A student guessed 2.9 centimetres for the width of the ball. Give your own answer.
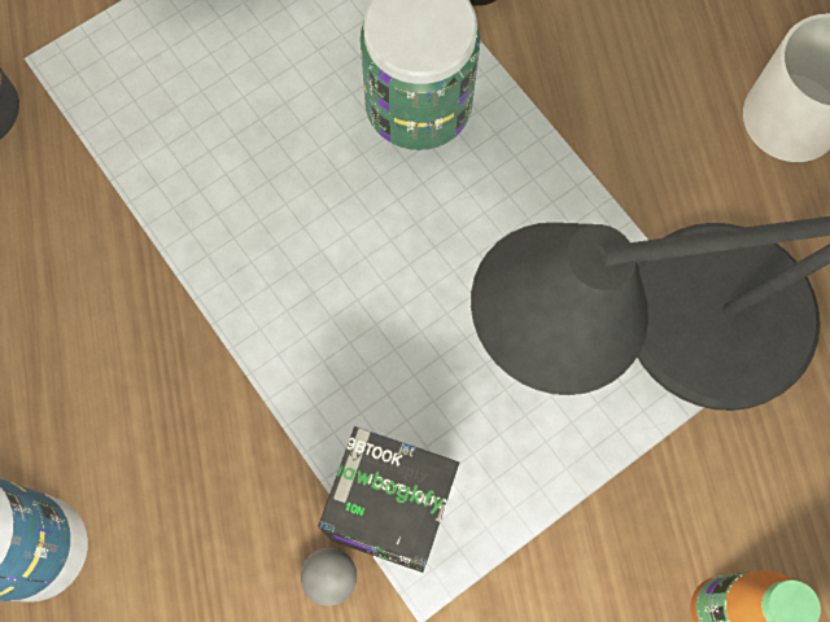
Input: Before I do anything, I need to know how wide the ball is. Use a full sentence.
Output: Width-wise, the ball comes in at 3.8 centimetres.
